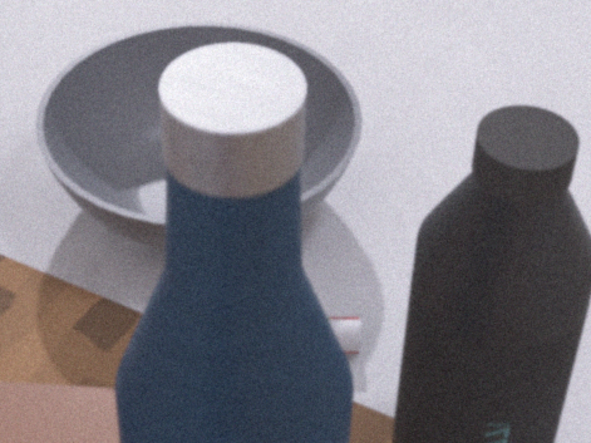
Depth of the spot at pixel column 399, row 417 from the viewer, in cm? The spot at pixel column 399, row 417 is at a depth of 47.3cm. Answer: 47.3
